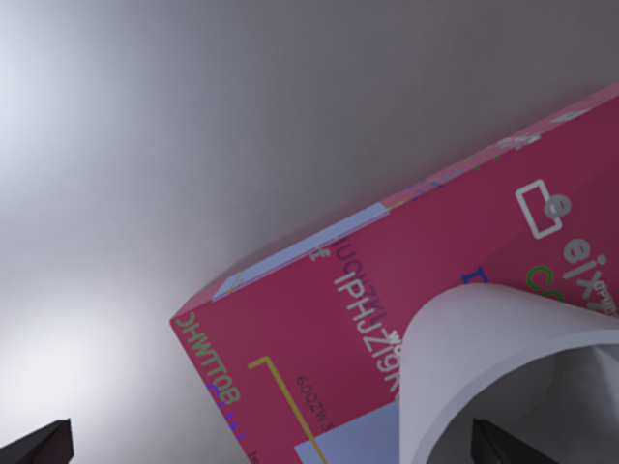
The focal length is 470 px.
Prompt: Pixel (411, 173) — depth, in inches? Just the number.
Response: 8

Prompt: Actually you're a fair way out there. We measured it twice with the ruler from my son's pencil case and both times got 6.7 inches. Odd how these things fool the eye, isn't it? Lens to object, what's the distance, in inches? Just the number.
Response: 6.7

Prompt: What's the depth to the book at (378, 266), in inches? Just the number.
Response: 5.8

